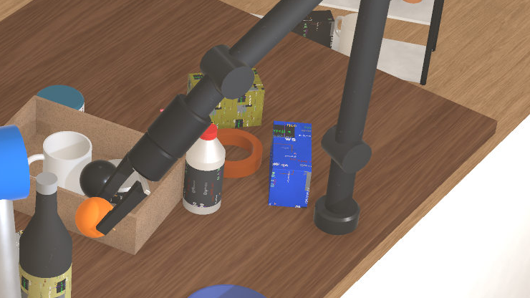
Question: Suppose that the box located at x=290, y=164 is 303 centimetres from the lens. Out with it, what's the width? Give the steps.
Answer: Depth ≈ 303.0 cm (given)
Endpoints: (269, 164), (310, 165)
Size in pixels = √((310 - 269)² + (165 - 164)²) = 41 px
Focal length ≈ 1810 px
Real size = depth × size in pixels / focal length = 303.0 × 41 / 1810 = 6.9 cm
